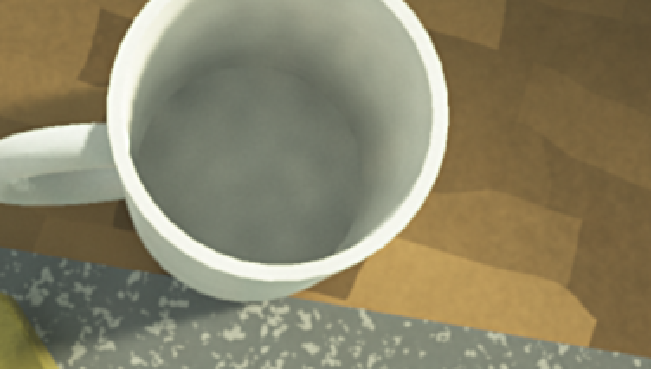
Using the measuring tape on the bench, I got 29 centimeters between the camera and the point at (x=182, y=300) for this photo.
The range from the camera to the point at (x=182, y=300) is 29 centimeters.
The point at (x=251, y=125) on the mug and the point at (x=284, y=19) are 4.6 centimeters apart.
